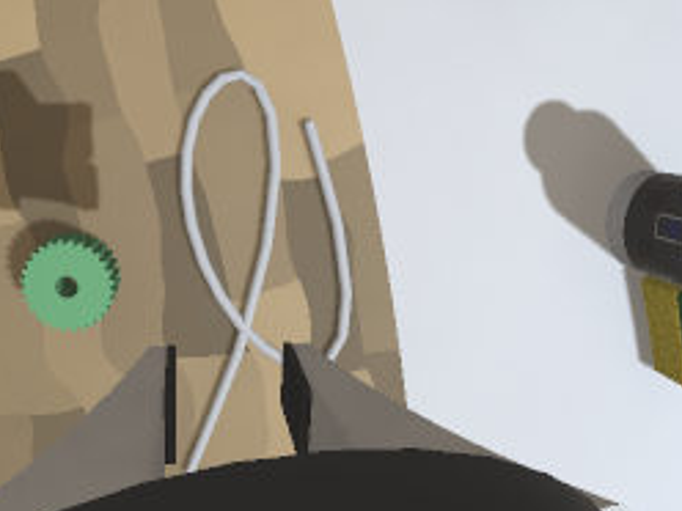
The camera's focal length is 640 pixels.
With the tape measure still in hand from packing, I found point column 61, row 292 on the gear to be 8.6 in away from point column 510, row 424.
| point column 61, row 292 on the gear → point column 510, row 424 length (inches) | 8.6 |
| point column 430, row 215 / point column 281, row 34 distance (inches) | 3.9 |
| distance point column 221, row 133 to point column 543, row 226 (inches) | 6 |
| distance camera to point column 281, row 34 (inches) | 9.6 |
